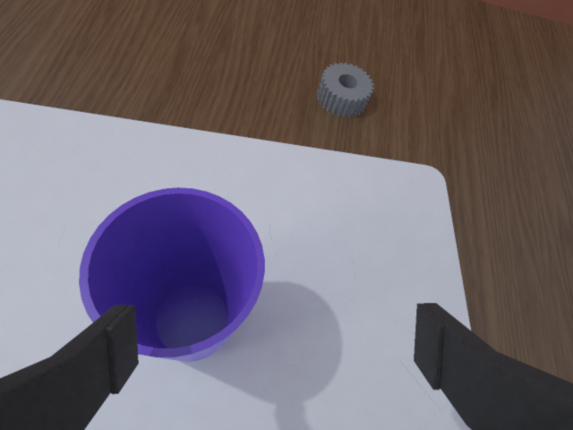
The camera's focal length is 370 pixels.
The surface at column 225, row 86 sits 330 mm from the camera.
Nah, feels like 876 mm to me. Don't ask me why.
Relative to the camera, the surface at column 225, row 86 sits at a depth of 330 mm.
